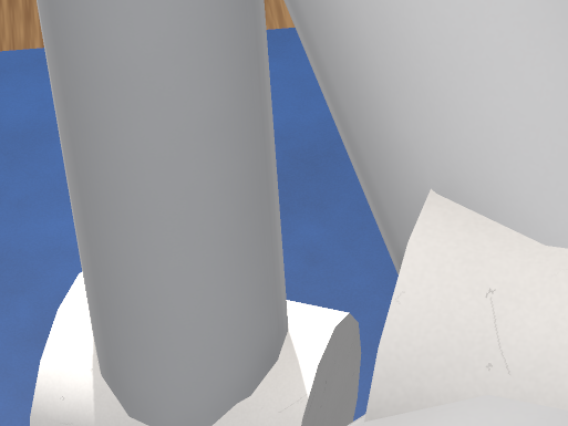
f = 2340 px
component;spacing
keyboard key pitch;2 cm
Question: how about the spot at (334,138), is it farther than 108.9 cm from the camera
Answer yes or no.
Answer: no

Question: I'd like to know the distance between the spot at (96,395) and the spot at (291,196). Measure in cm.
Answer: around 27.9 cm

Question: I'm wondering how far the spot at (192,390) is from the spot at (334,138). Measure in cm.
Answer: around 32.6 cm

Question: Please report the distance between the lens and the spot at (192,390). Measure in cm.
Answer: around 61.7 cm

